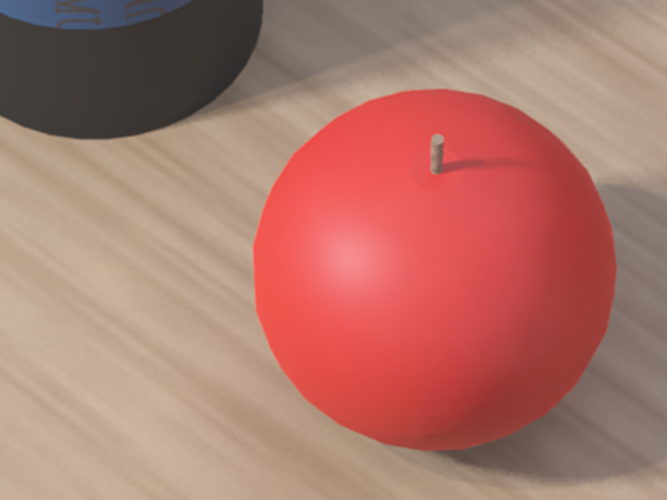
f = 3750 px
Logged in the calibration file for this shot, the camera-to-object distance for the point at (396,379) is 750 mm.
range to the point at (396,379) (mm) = 750
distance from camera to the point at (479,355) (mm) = 747
